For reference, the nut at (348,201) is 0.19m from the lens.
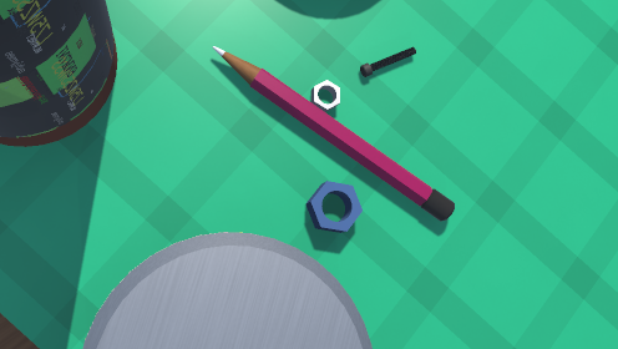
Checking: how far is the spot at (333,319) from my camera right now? 0.16m.
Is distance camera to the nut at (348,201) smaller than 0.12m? No.
